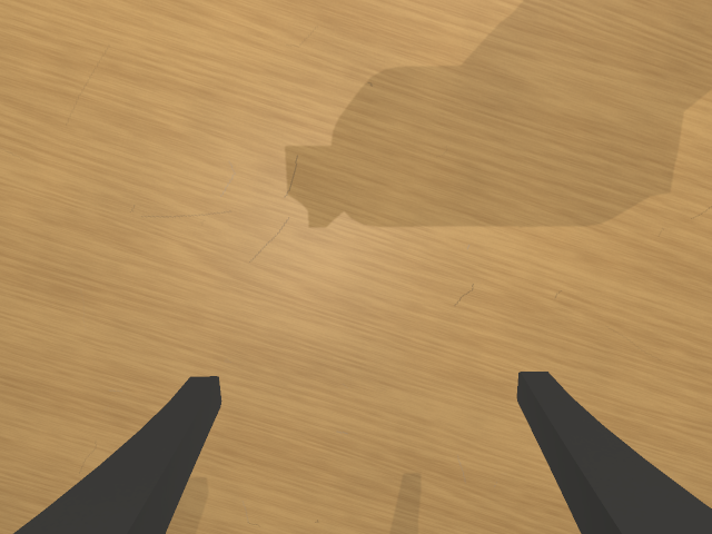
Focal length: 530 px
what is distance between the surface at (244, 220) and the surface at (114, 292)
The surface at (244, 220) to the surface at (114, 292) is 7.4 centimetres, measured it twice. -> 7.4 centimetres
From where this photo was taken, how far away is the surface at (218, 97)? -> 22.2 centimetres
